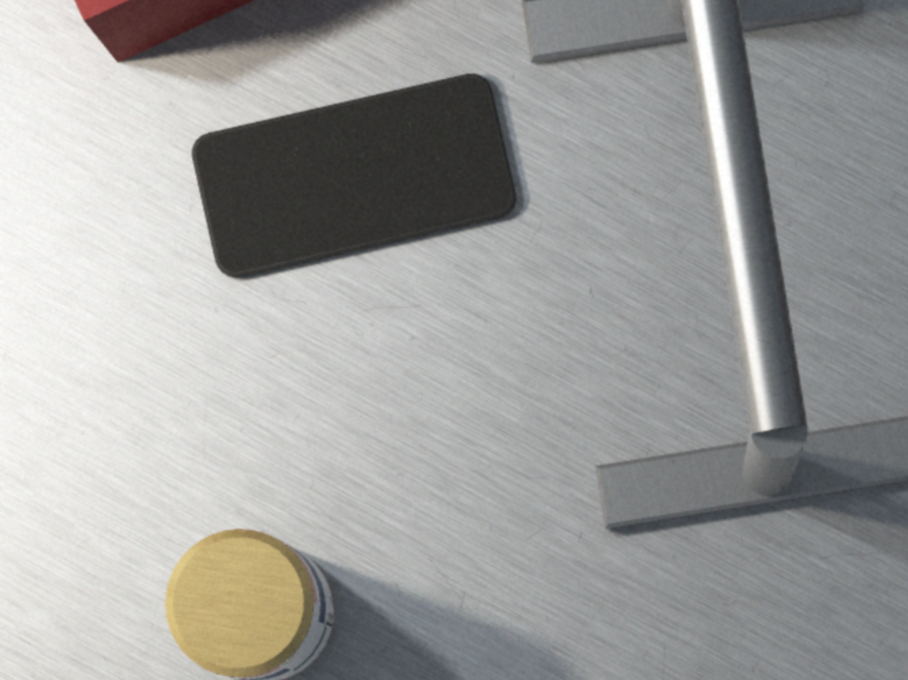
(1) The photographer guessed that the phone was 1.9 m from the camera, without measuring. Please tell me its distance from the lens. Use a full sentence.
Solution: The phone sits 2.1 m from the camera.
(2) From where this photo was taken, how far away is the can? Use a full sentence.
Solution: Relative to the camera, the can sits at a depth of 1.97 m.
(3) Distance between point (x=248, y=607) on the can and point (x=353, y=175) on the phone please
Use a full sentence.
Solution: Taking depth into account, point (x=248, y=607) on the can and point (x=353, y=175) on the phone are 0.24 m apart.
